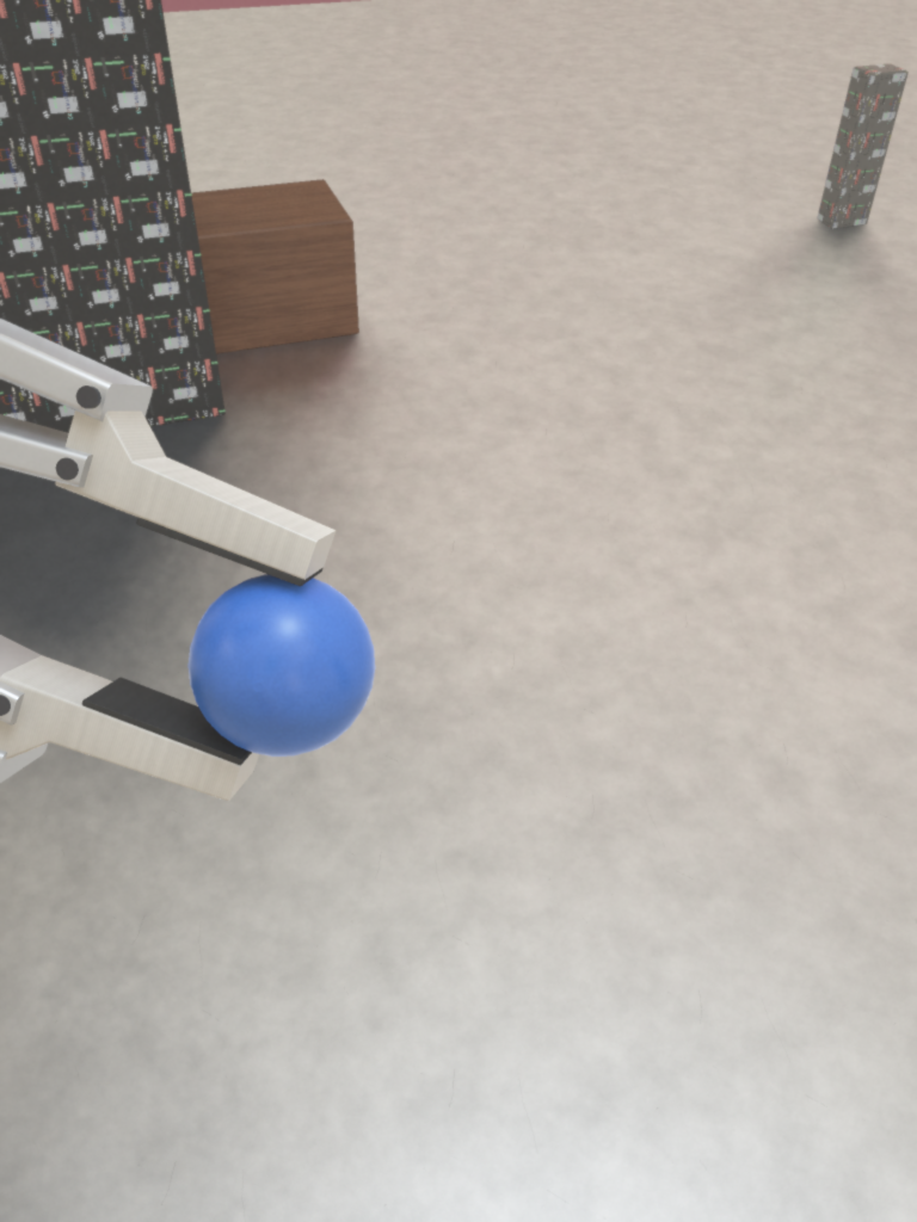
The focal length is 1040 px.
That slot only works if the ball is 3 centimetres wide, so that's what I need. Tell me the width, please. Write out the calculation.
Depth: about 21.8 cm
Opposite edges: (189, 659), (374, 673)
Apparent size = sqrt((374 - 189)^2 + (673 - 659)^2) = 186 px
True size = depth * apparent size / focal length = 21.8 * 186 / 1040 = 3.9 cm
